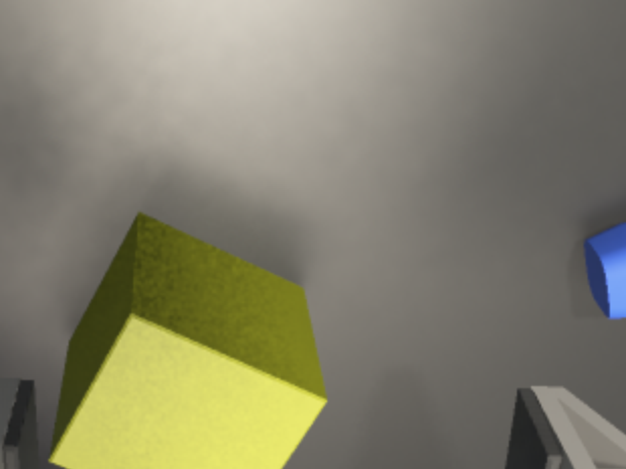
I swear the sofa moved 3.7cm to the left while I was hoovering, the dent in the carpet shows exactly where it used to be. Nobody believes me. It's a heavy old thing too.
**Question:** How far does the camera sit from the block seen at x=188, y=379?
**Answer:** 16.5cm.

